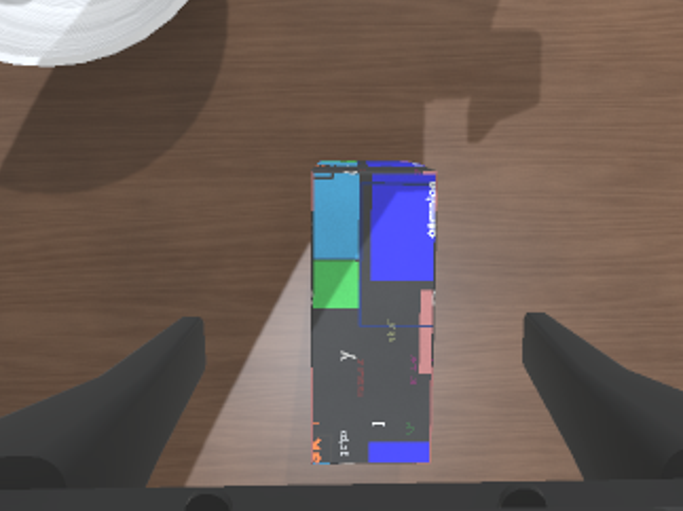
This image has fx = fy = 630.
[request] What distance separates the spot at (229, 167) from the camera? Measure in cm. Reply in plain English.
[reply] Roughly 25.8 centimeters.
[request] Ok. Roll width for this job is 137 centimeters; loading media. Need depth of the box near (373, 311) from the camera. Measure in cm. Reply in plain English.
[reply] I'd estimate 18.8 centimeters.
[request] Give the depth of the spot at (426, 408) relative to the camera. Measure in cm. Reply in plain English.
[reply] The depth is 19.3 centimeters.
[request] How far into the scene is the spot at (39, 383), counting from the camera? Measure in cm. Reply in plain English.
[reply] The depth is 27.6 centimeters.
